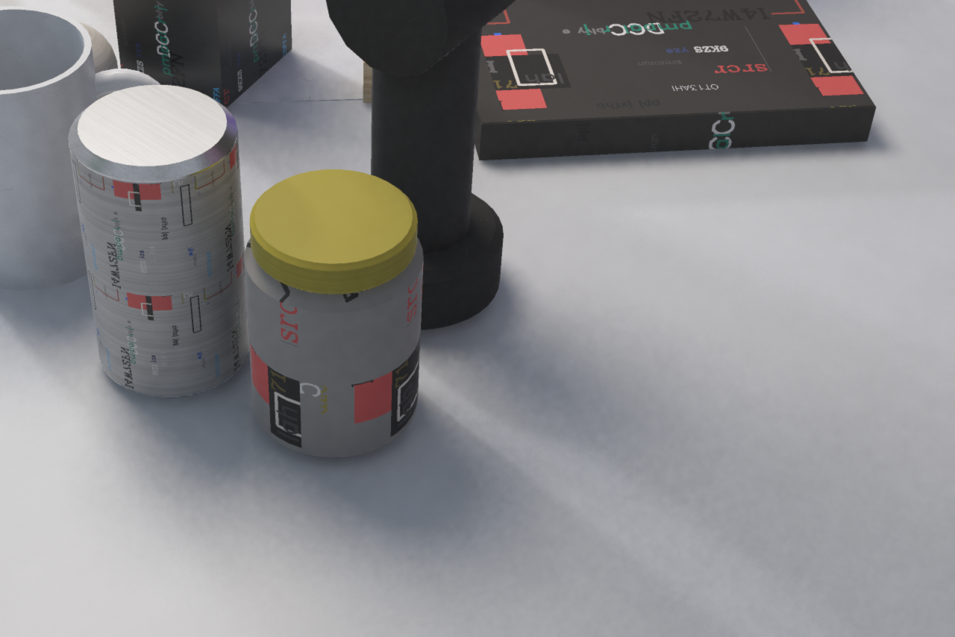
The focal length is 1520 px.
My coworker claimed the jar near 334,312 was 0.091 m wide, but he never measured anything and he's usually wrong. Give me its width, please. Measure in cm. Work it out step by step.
Depth: about 60.5 cm
Edge pixels: (248, 313), (421, 313)
Span in pixels = 421 - 248 = 173 px
Physical span = depth * span in pixels / focal length = 60.5 * 173 / 1520 = 6.9 cm
